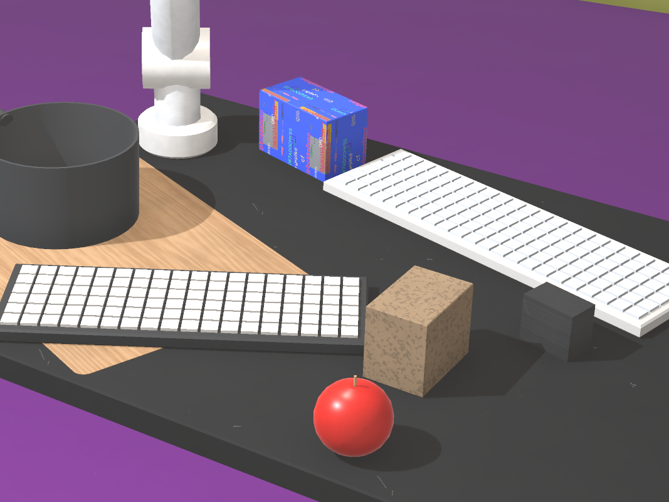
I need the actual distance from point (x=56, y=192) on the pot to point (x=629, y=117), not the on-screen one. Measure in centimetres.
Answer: 263 cm.
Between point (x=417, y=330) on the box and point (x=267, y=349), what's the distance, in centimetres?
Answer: 16 cm.
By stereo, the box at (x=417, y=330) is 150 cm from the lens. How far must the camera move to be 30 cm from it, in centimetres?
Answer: 120 cm.
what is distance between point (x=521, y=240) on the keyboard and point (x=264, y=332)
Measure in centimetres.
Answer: 34 cm.
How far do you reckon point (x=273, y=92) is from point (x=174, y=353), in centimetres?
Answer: 48 cm.
